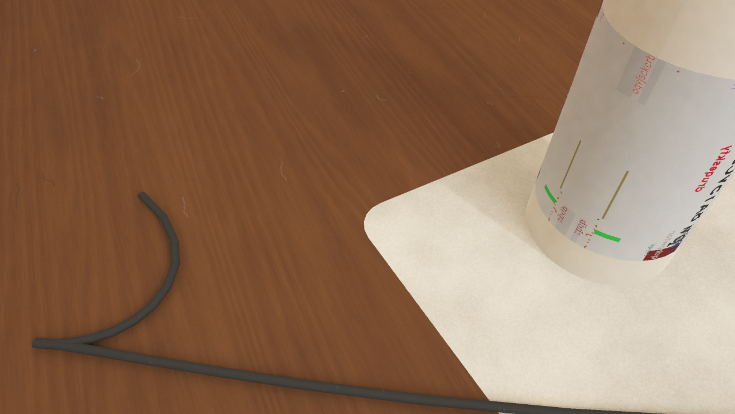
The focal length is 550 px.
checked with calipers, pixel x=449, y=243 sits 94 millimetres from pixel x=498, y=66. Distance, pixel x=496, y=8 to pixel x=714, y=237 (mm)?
138 millimetres.
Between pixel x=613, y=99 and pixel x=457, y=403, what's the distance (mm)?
73 millimetres.
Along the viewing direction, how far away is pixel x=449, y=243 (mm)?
155 millimetres.
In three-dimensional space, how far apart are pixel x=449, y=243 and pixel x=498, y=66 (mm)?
94 millimetres.
